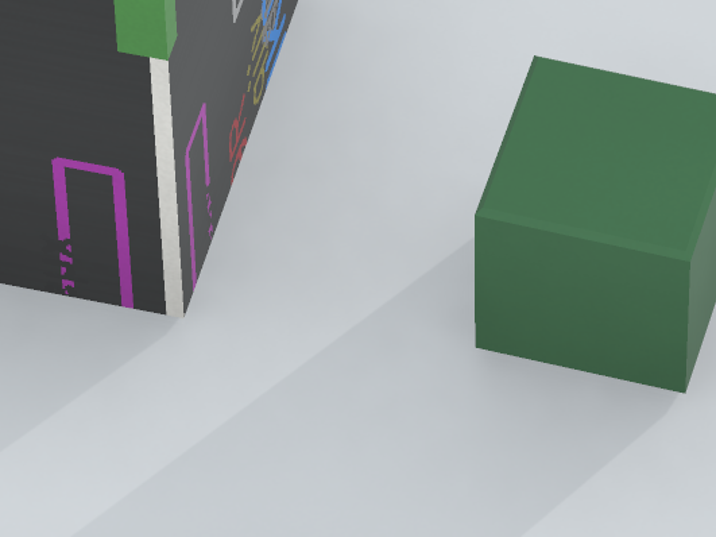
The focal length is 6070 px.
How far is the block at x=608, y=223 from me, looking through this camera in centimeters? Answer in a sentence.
I'd say 88.8 centimeters.
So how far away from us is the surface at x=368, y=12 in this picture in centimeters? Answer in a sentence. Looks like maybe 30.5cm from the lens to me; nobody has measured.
I'd say 95.9 centimeters.
